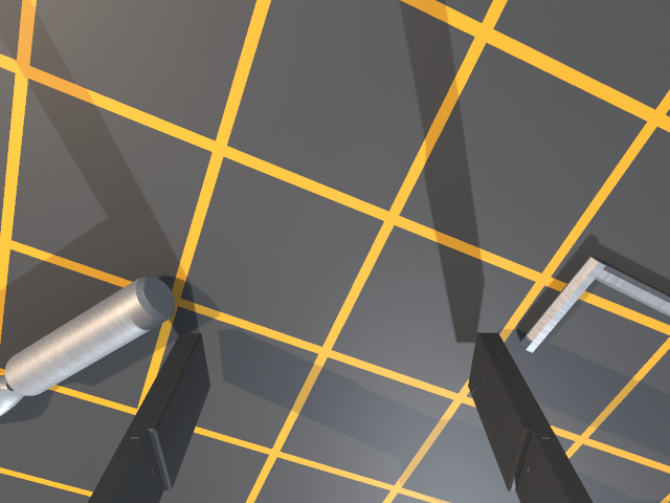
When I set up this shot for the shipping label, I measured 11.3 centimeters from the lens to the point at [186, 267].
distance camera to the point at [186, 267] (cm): 11.3
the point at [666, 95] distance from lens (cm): 9.4
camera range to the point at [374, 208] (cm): 10.6
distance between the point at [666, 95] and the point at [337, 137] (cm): 7.4
